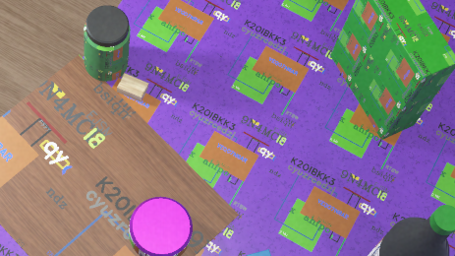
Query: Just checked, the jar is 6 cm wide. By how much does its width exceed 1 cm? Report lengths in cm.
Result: 5
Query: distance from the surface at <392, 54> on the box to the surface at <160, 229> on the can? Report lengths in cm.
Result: 38
